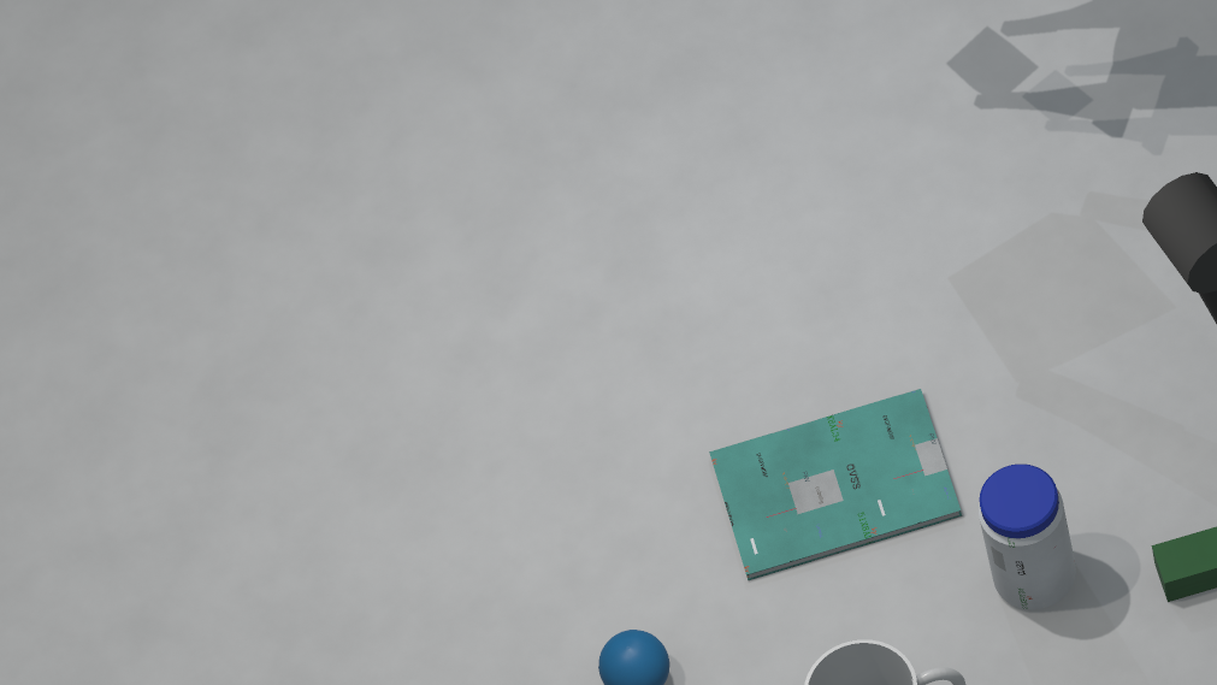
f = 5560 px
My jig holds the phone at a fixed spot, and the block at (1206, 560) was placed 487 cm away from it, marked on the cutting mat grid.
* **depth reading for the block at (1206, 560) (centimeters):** 487
